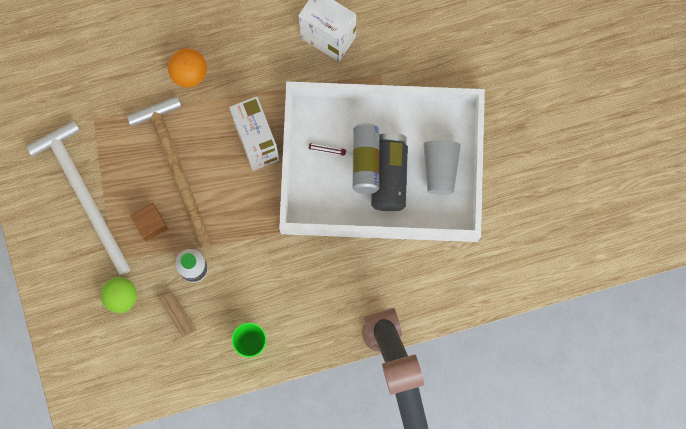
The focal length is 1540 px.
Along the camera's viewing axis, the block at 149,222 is 308 cm out.
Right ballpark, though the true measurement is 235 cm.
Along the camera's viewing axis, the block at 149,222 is 235 cm out.
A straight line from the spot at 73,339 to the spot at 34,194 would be 24 cm long.
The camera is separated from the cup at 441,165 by 235 cm.
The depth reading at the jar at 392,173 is 235 cm.
